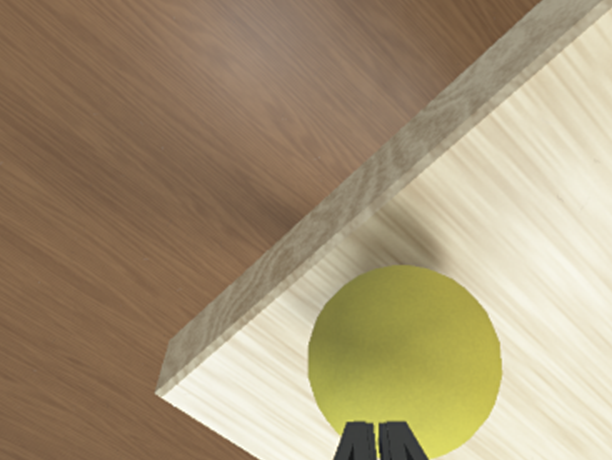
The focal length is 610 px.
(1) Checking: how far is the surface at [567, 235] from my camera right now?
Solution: That's 0.164 m.
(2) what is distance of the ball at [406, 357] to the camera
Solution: That's 0.13 m.
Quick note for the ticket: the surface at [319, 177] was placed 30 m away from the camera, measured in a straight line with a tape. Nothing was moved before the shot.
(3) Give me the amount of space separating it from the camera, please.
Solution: That 30 m doesn't fit this picture. I'd estimate 1.092 m.
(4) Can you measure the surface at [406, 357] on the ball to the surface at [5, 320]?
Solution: Just about 1.282 m.
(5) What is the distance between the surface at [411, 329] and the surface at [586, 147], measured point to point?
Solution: Roughly 0.066 m in a straight line.
